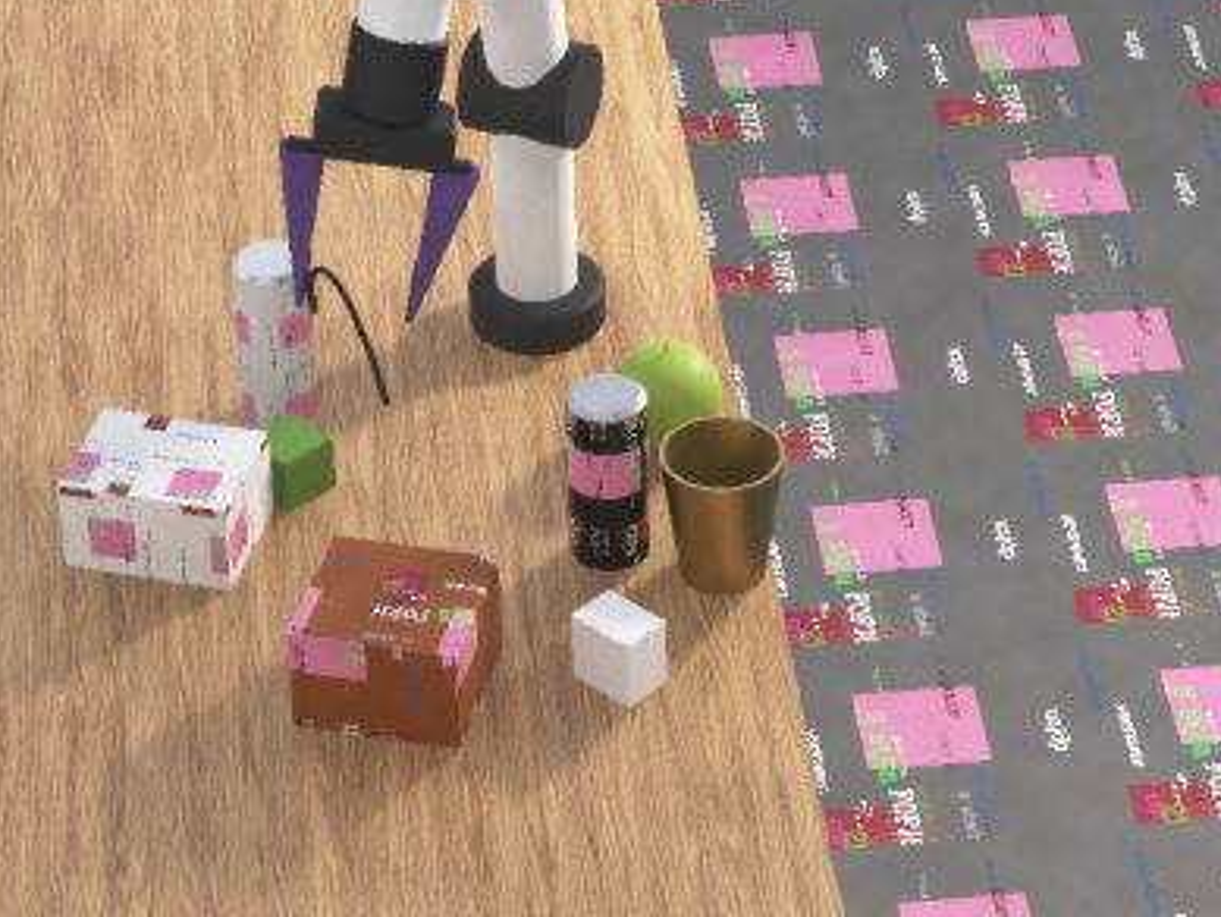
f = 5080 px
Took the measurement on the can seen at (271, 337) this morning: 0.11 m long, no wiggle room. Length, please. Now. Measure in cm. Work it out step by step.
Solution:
Physical size ≈ 11.0 cm, as given
There's nothing to calculate: the length is 11.0 cm.
